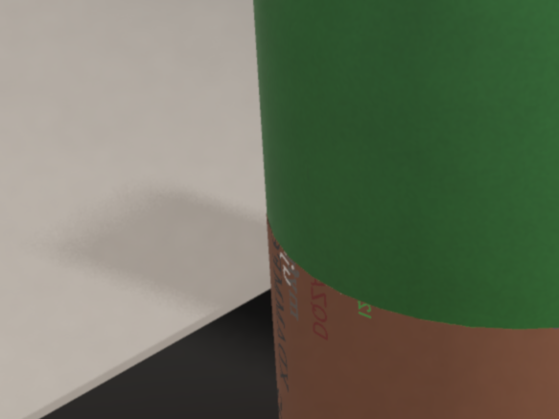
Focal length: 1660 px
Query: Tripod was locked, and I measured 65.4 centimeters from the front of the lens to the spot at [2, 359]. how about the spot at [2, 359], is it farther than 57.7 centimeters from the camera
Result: Yes.
